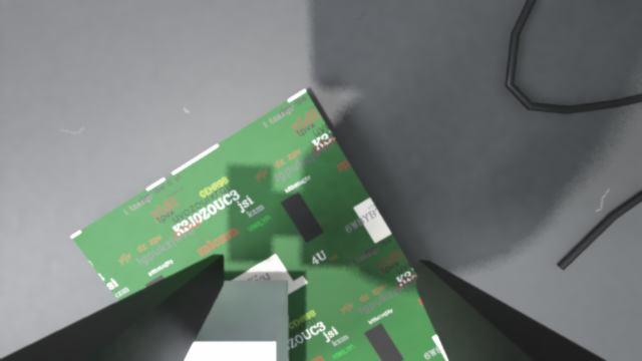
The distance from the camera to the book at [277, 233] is 14.8 cm.
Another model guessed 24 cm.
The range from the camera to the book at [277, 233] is 14.8 cm.
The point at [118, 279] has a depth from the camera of 15 cm.
